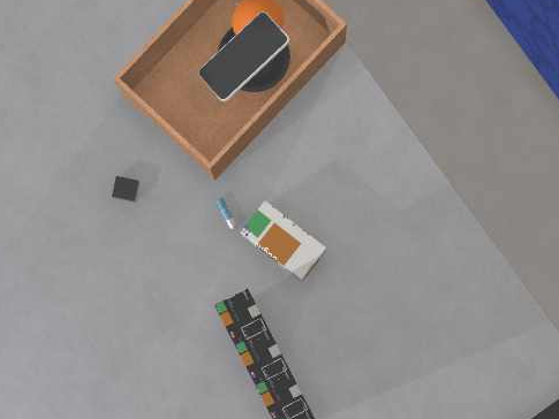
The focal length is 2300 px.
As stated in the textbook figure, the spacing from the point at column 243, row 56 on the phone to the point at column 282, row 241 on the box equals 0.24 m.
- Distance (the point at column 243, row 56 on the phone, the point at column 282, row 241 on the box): 0.24 m
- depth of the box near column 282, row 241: 2.93 m
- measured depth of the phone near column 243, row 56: 2.91 m
